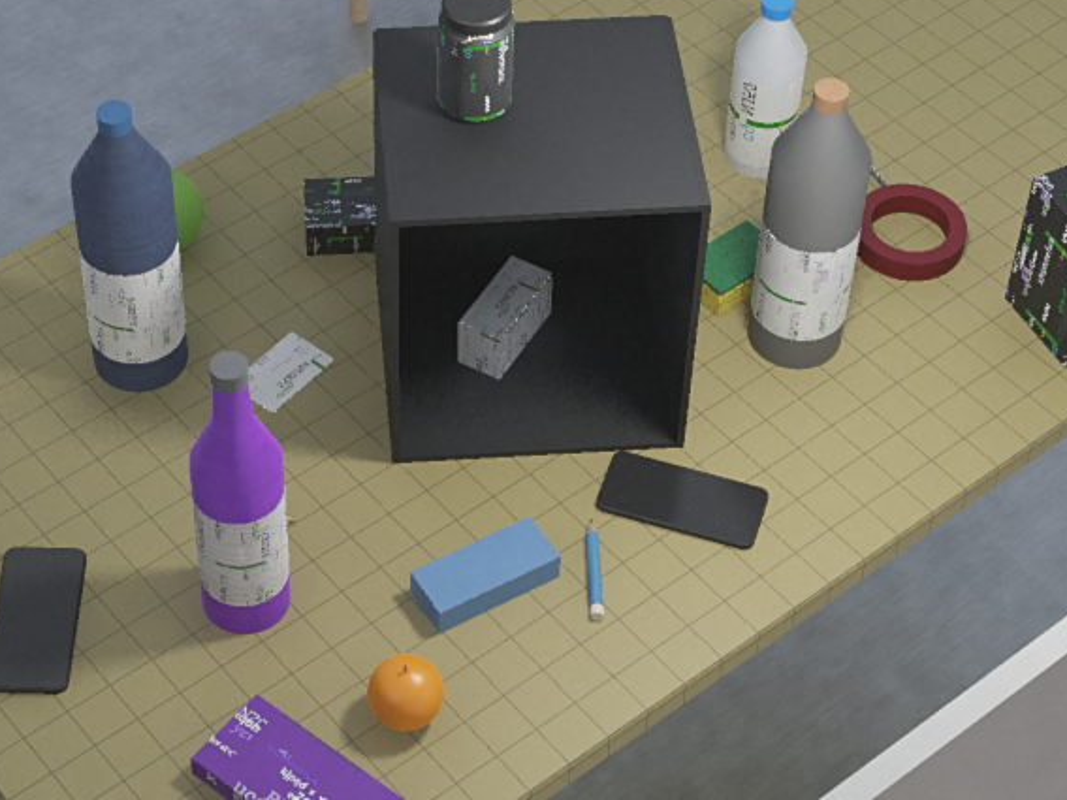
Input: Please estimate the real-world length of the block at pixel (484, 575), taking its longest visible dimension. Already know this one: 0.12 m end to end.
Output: 0.12 m end to end.
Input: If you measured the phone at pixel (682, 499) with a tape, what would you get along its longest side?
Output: It's 0.14 m long.
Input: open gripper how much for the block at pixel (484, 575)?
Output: 0.05 m
